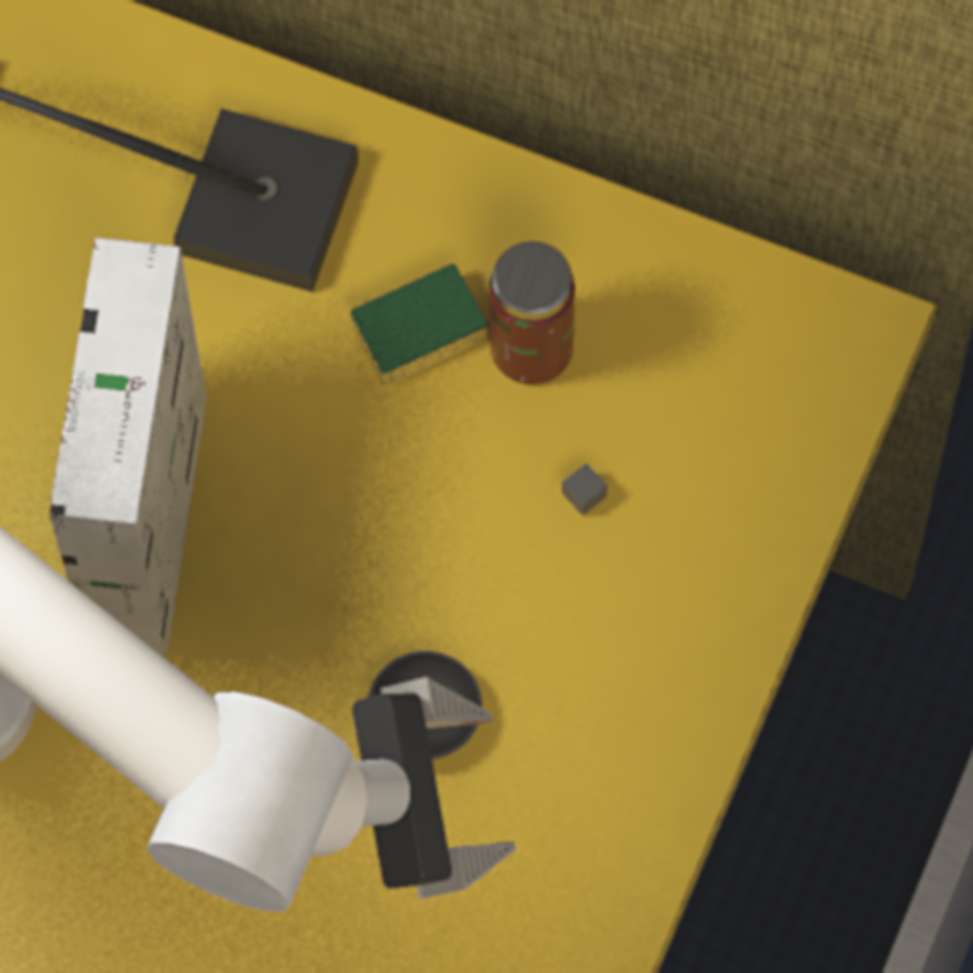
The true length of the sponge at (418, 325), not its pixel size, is 0.09 metres.
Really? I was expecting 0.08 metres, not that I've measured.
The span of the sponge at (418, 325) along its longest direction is 0.09 metres.
